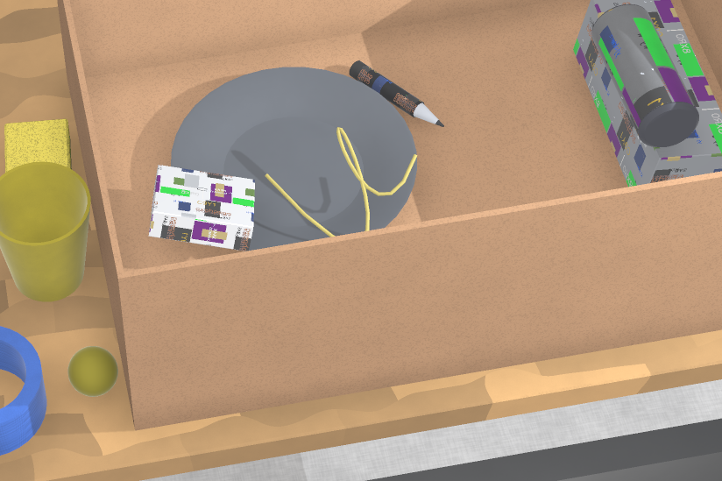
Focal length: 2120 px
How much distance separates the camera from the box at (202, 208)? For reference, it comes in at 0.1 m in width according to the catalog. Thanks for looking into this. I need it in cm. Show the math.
Real size = 10.0 cm (your figure)
Opposite edges: (153, 200), (253, 215)
Apparent size = sqrt((253 - 153)**2 + (215 - 200)**2) = 101 px
Distance from the camera = focal length * real size / apparent size = 2120 * 10.0 / 101 = 209.9 cm
